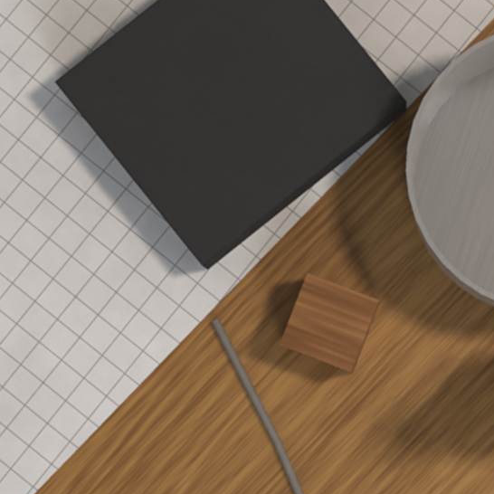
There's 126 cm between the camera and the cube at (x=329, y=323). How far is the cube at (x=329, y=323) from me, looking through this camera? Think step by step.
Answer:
Distance from the camera = 126.0 cm (your figure)
So the depth is 126.0 cm.
